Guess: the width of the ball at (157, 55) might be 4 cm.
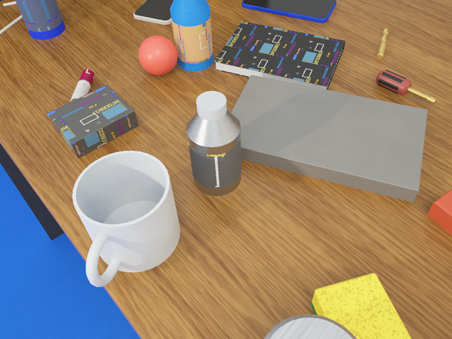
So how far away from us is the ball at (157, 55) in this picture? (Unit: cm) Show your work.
Physical span ~ 5.5 cm
Edge pixels: (138, 55), (177, 55)
Span in the image = 177 - 138 = 39 px
Focal length ~ 430 px
Distance from the camera = focal length * physical span / span in the image = 430 * 5.5 / 39 = 60.6 cm
